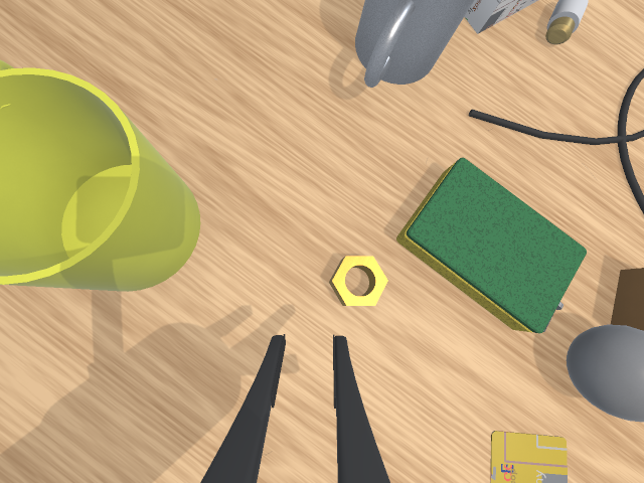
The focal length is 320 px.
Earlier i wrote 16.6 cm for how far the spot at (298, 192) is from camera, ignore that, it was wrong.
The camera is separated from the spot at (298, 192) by 23.3 cm.
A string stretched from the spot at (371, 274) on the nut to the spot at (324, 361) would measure 6.6 cm.
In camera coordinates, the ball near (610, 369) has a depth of 18.9 cm.
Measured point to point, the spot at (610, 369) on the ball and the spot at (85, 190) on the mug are 34.3 cm apart.
